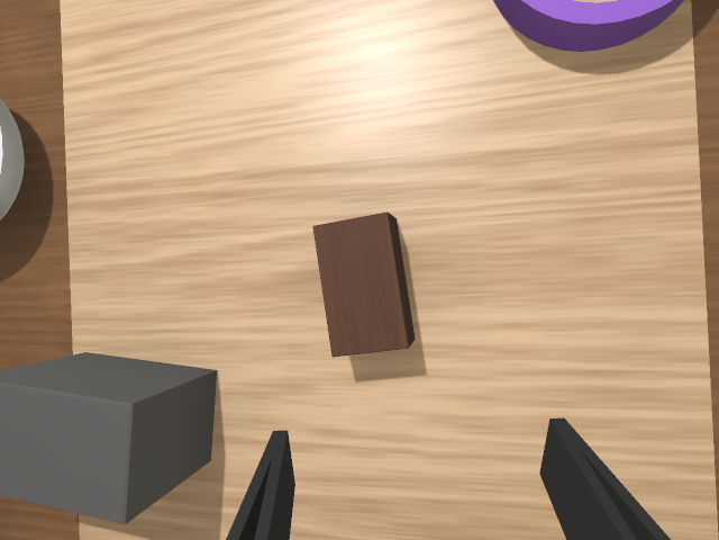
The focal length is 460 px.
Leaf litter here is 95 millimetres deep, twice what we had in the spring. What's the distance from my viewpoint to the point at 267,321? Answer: About 243 millimetres.
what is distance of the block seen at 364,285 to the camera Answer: About 204 millimetres.
